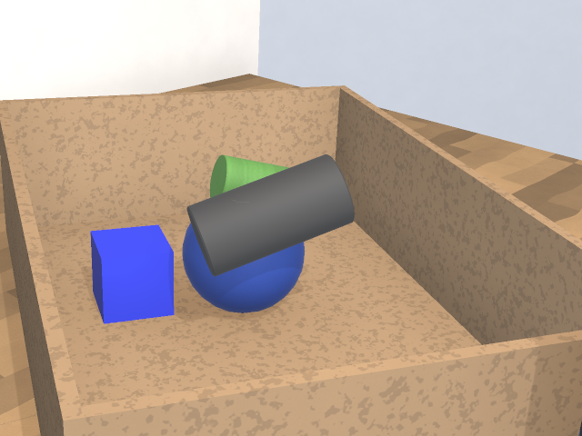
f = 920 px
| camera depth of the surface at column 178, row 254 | 49 centimetres |
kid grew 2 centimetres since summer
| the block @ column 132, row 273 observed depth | 41 centimetres |
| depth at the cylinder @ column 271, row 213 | 37 centimetres |
